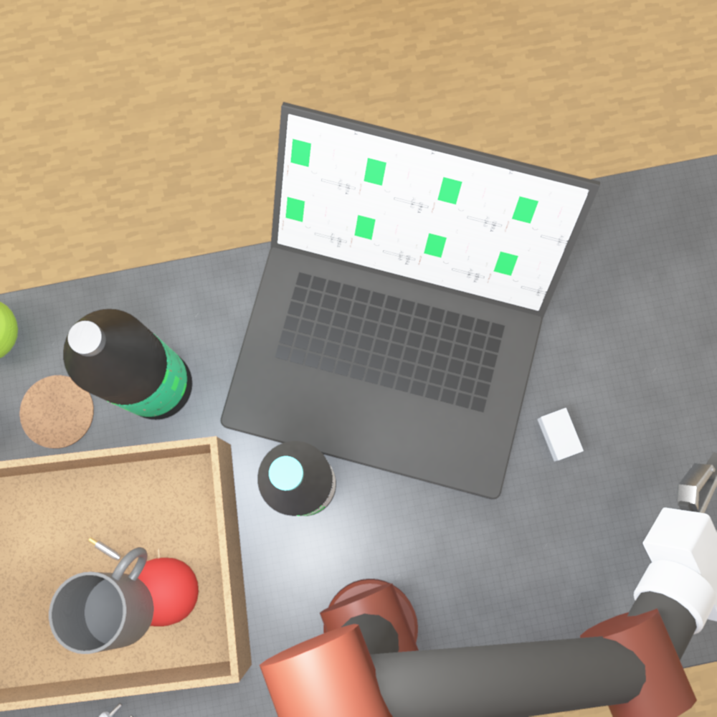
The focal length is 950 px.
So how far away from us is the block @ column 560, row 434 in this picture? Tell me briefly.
In camera coordinates, the block @ column 560, row 434 has a depth of 113.2cm.
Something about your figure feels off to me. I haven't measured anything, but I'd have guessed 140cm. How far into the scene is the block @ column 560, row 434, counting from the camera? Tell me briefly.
Relative to the camera, the block @ column 560, row 434 sits at a depth of 113.2cm.
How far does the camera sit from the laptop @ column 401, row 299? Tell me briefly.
The z-distance from the camera to the laptop @ column 401, row 299 is 117.3cm.
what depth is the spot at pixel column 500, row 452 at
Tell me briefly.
Along the camera's viewing axis, the spot at pixel column 500, row 452 is 114.2cm out.
